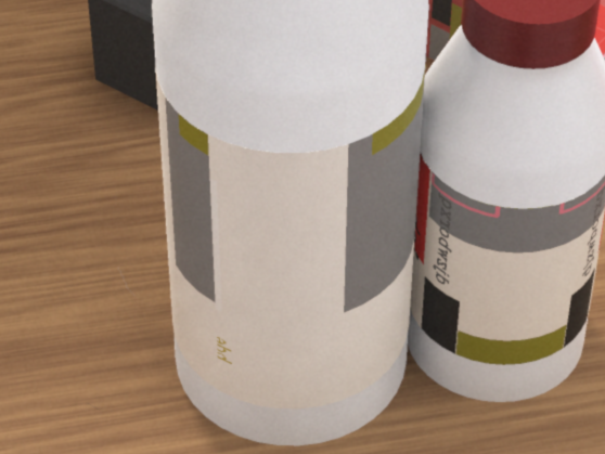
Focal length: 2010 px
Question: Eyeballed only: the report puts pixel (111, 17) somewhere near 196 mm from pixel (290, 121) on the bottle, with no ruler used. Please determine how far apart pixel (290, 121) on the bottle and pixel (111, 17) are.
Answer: Approximately 161 mm

